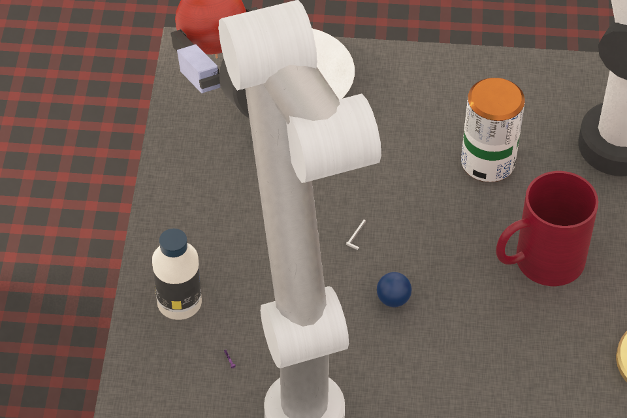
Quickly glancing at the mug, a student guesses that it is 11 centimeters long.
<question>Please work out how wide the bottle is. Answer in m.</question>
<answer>It's about 0.05 m across.</answer>
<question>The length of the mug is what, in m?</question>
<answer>Around 0.13 m long.</answer>
